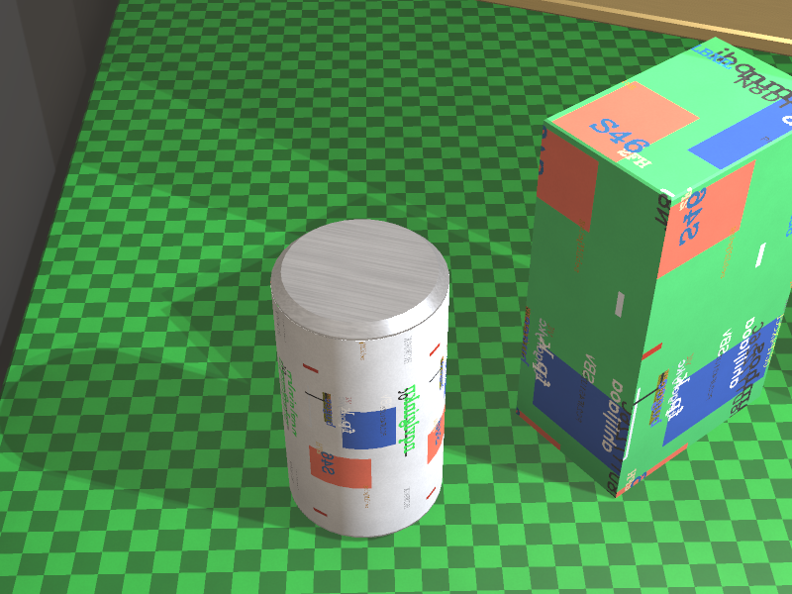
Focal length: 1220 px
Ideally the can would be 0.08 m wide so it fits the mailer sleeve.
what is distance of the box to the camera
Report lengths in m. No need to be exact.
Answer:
0.43
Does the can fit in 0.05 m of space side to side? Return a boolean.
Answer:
false
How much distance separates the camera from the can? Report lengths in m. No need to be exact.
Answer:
0.44
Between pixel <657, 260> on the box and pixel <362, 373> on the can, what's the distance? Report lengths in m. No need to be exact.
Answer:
0.11
